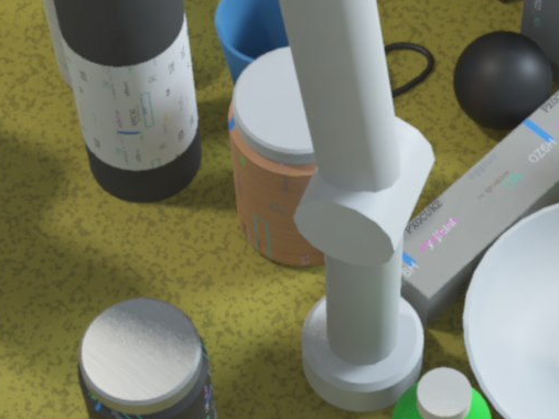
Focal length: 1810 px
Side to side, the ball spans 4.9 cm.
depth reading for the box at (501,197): 87.3 cm
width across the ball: 4.9 cm
